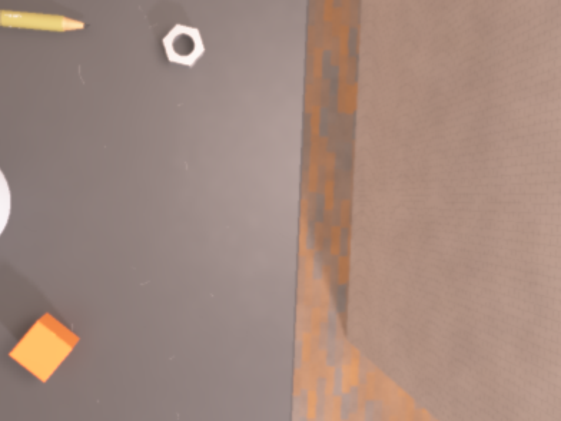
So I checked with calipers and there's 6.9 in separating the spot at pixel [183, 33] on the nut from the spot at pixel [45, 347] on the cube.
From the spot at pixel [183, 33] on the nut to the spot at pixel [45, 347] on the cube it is 6.9 in.
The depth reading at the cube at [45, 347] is 11.8 in.
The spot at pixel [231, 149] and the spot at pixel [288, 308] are 3.7 in apart.
